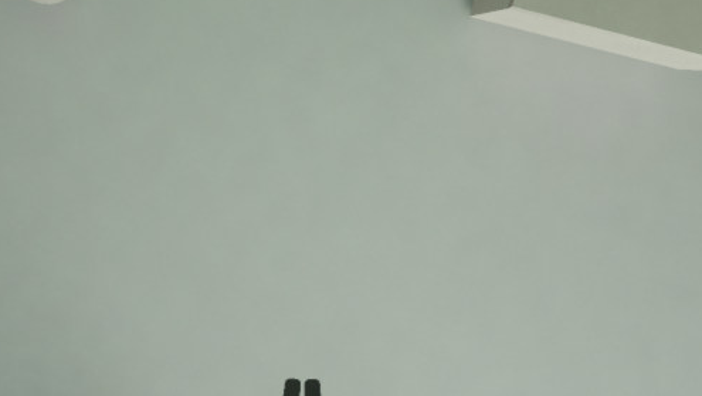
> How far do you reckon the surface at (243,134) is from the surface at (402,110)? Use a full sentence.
As the crow flies, the surface at (243,134) to the surface at (402,110) is 0.057 m.
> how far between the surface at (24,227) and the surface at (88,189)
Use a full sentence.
Taking depth into account, the surface at (24,227) and the surface at (88,189) are 0.028 m apart.
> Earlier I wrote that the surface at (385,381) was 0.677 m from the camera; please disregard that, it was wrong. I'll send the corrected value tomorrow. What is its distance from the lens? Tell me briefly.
The depth of the surface at (385,381) is 0.234 m.
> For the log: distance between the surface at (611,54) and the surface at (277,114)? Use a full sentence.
The segment joining the surface at (611,54) and the surface at (277,114) has a length of 0.12 m.
